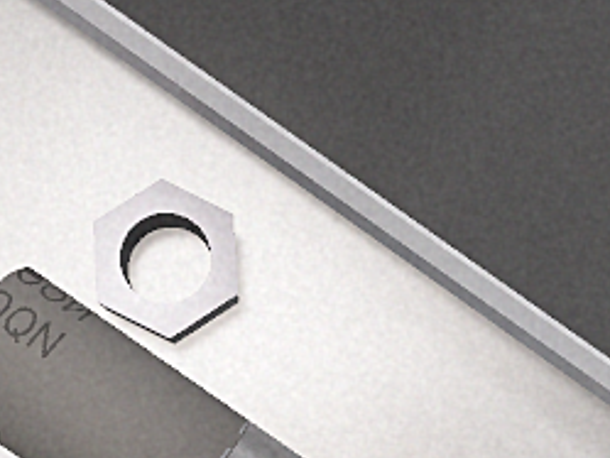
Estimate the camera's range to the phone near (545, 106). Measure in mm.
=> 94
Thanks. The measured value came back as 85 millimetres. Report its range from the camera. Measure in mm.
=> 85
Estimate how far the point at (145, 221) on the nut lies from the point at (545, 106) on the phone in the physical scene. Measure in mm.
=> 35
